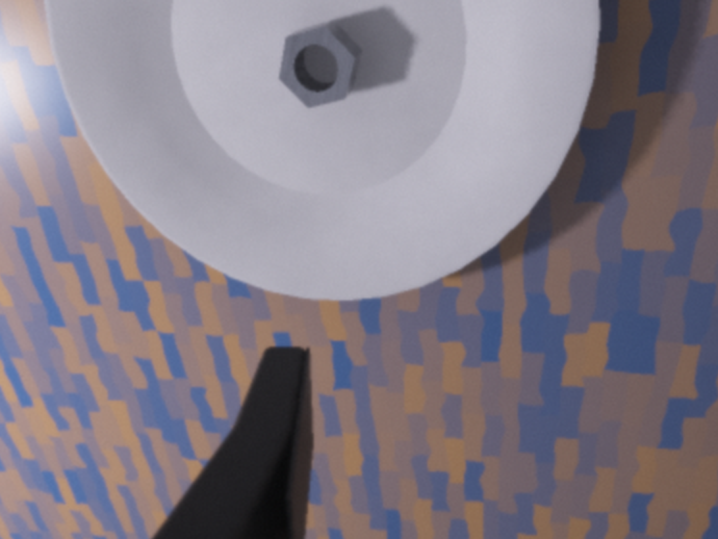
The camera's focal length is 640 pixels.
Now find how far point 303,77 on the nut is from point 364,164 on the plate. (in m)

0.052m.

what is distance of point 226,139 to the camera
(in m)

0.33m.

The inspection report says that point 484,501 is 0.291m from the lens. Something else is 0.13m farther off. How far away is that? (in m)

0.421m.

